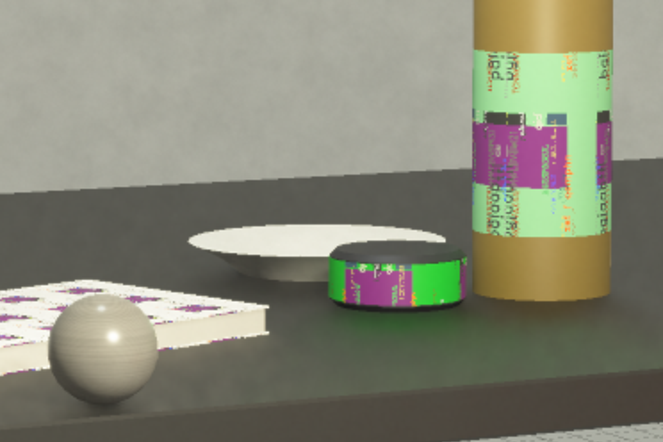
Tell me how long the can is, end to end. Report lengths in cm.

about 8 cm

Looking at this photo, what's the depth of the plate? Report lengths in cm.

about 213 cm

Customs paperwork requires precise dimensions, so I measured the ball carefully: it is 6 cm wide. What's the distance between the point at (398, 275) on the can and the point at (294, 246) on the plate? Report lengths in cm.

about 28 cm

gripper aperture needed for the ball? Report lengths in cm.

6 cm

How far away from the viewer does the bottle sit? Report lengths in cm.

about 209 cm

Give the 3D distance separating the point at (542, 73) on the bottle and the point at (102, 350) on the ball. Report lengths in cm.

about 52 cm

